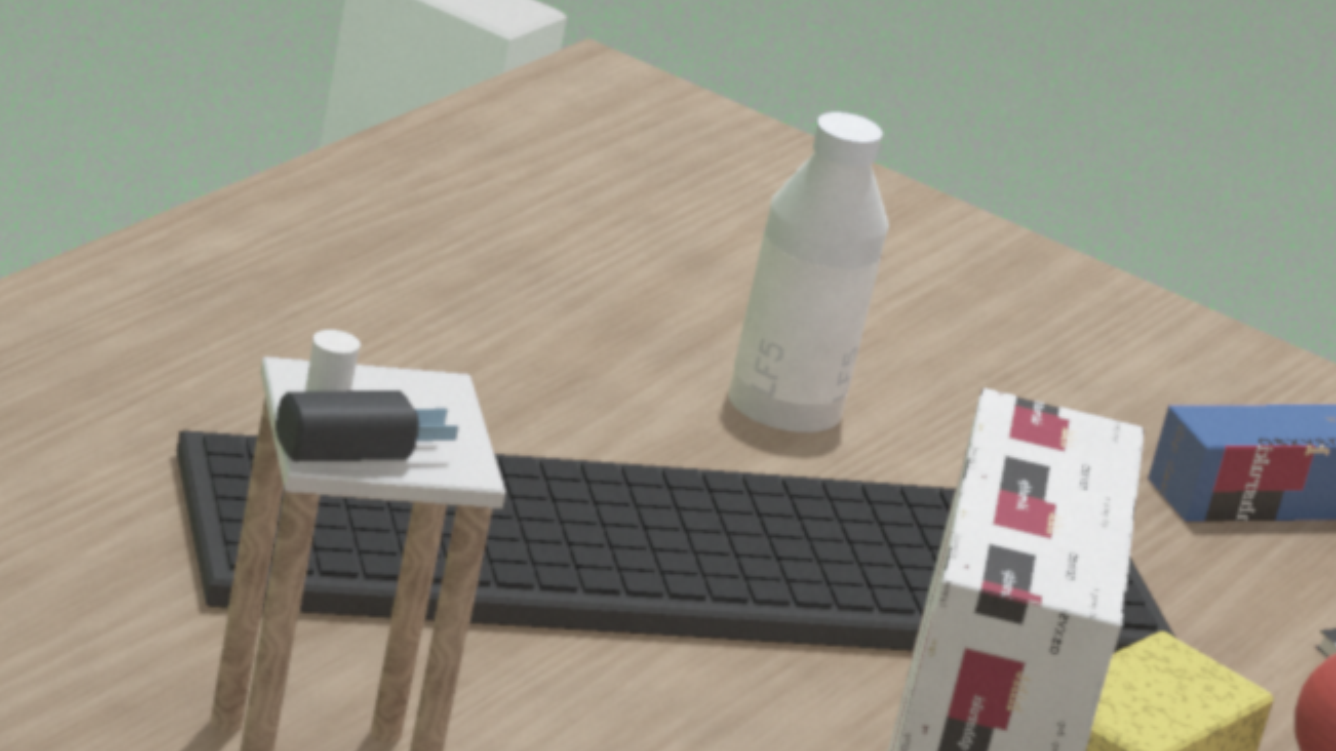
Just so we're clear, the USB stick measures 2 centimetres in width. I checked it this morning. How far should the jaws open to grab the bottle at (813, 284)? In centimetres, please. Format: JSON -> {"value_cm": 6}
